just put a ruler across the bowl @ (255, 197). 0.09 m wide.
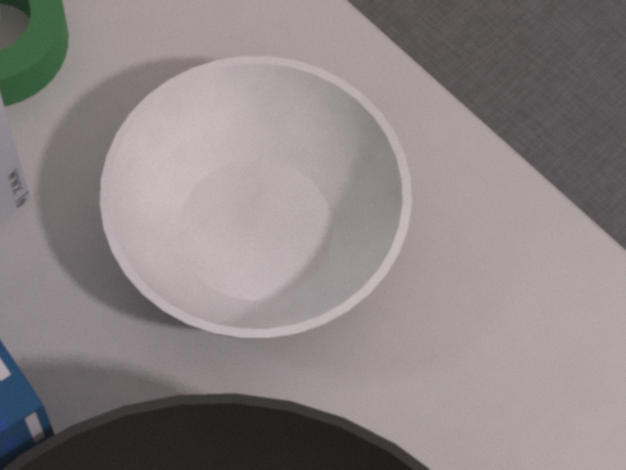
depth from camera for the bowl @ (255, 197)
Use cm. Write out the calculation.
Actual span ≈ 9.0 cm (as stated)
Endpoints: (100, 197), (411, 197)
Span in pixels = 411 − 100 = 311 px
Focal length ≈ 1660 px
Distance = focal length × actual span ÷ span in pixels = 1660 × 9.0 ÷ 311 = 48.0 cm
